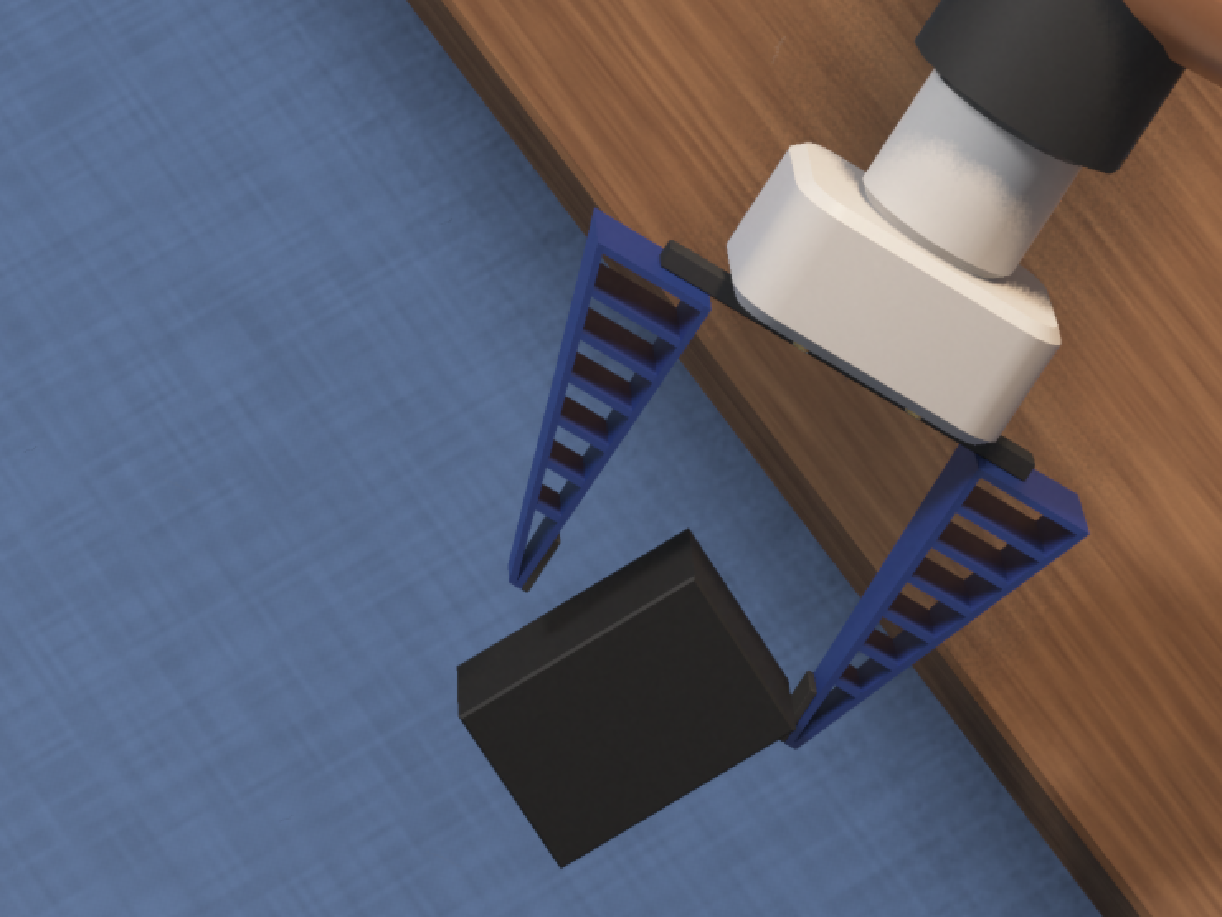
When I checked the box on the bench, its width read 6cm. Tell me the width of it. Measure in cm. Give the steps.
Real size = 6.0 cm (given)
So the width is 6.0 cm.
